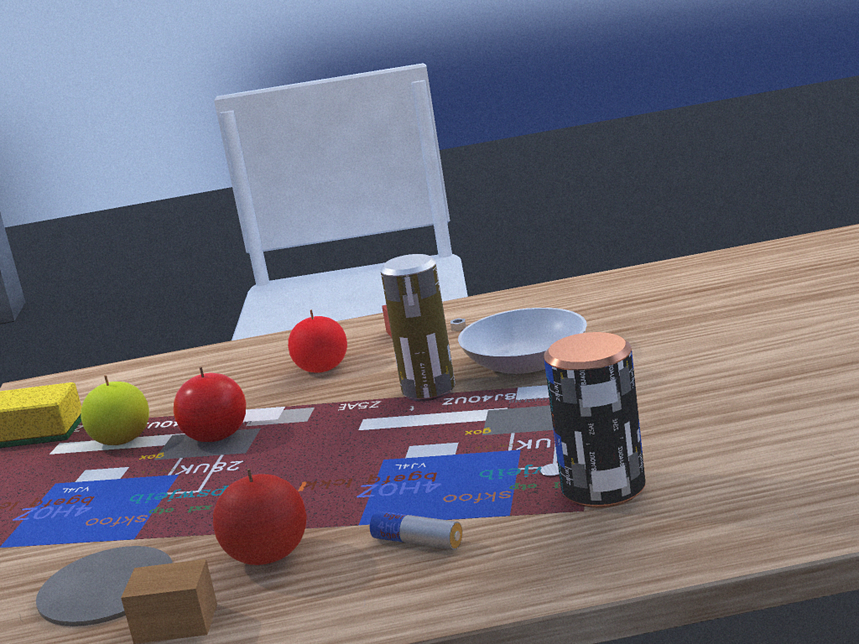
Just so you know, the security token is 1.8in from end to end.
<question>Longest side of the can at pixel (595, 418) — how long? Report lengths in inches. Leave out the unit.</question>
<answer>5.2</answer>
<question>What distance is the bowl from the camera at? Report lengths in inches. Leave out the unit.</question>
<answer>50.7</answer>
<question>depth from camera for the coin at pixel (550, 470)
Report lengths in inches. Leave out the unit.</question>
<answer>40.1</answer>
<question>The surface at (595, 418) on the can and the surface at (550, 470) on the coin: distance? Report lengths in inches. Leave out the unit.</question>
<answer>4.3</answer>
